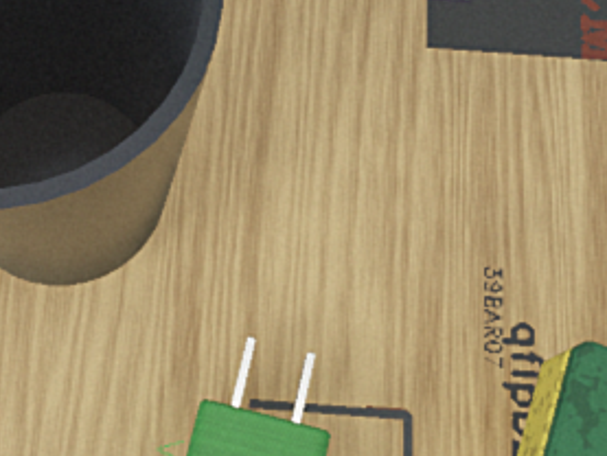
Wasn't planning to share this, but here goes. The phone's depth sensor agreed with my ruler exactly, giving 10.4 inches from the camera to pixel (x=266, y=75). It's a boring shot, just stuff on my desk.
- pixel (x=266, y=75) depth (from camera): 10.4 inches
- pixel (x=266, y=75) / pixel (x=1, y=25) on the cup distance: 2.6 inches
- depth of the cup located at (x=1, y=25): 8.8 inches
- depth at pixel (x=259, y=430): 8.8 inches
